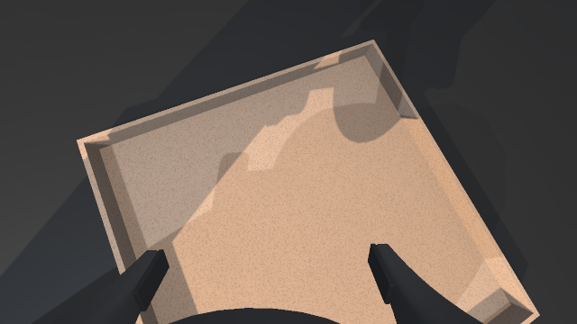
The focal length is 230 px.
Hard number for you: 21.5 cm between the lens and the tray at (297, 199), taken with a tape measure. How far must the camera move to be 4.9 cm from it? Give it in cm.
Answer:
16.6 cm
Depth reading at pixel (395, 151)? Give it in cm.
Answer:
24 cm
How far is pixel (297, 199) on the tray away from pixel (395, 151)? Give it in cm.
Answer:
11.8 cm
